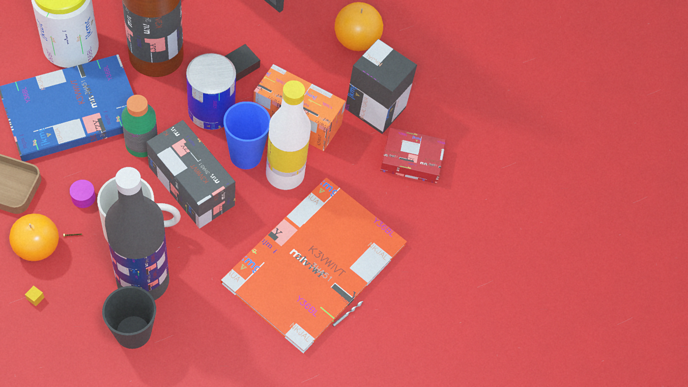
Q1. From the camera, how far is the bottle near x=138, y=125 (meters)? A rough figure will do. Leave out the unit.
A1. 1.6

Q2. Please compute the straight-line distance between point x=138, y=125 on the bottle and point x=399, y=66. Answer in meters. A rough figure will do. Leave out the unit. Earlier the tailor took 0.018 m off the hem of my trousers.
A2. 0.4

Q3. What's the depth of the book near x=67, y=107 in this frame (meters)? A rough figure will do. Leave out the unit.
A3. 1.7

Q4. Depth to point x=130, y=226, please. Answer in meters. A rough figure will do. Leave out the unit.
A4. 1.4

